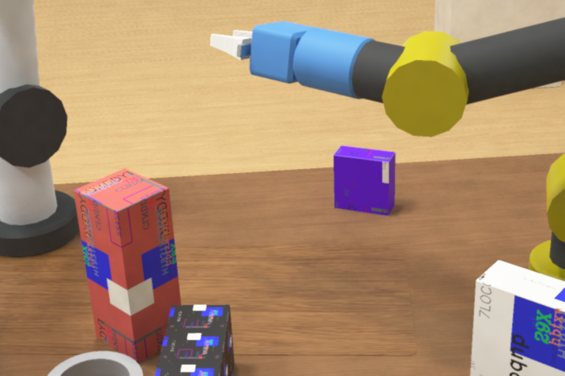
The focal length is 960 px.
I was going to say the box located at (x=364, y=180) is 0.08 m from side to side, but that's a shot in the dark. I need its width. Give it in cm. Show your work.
Depth ≈ 129.8 cm
Edge pixels: (333, 180), (394, 180)
Size in the image = 394 − 333 = 61 px
Real size = depth × size in the image / focal length = 129.8 × 61 / 960 = 8.2 cm
